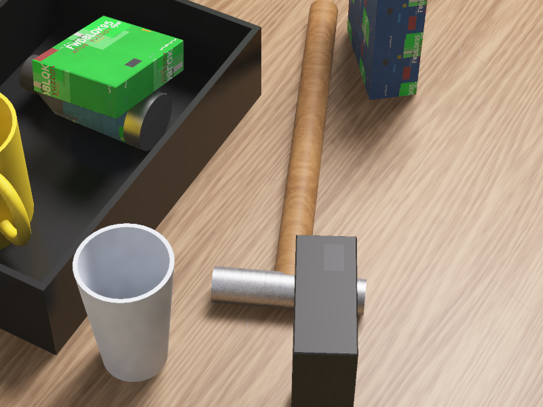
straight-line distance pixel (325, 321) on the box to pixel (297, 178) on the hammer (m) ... 0.277
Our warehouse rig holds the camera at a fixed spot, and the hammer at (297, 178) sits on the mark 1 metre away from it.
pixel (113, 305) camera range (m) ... 0.831
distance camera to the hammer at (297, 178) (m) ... 1
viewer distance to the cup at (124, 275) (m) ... 0.898
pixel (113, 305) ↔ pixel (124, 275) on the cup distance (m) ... 0.069
